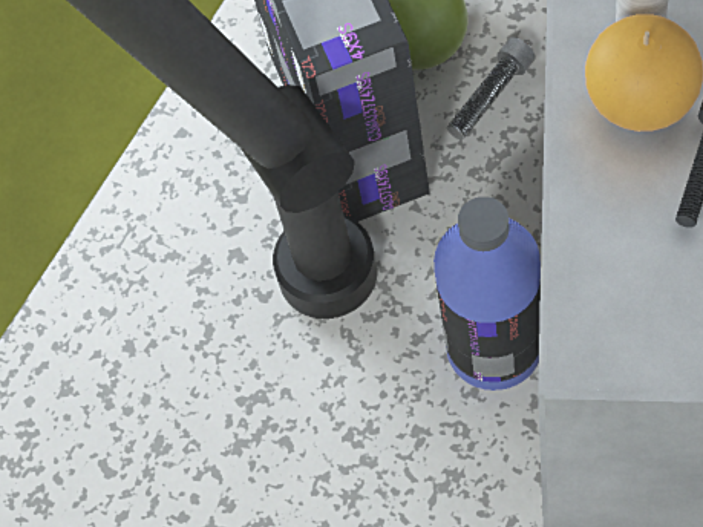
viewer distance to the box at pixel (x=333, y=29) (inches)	42.7
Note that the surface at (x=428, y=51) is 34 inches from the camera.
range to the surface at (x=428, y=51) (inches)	34
